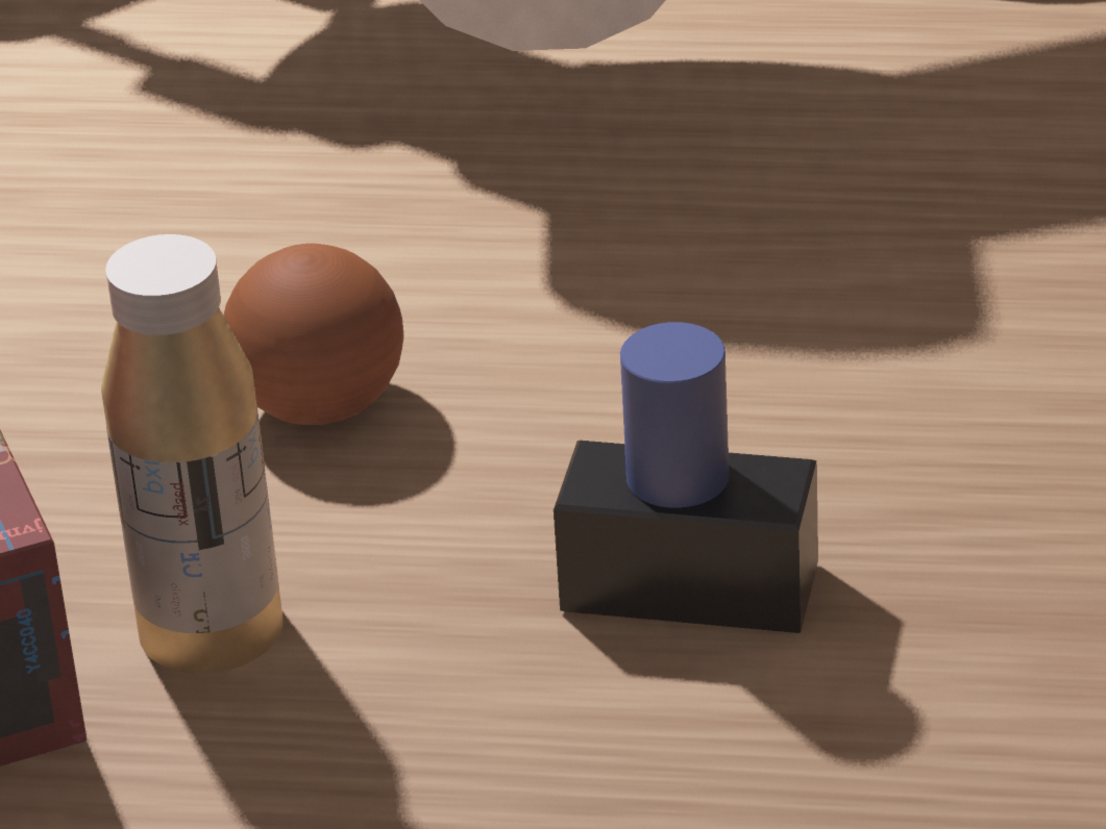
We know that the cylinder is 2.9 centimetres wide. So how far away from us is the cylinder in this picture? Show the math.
Actual span = 2.9 cm, as given
Opposite edges: (623, 417), (726, 412)
Apparent span = √((726 - 623)² + (417 - 412)²) = 103 px
Focal length ≈ 3670 px
Distance from the camera = focal length × actual span / apparent span = 3670 × 2.9 / 103 = 103.3 cm
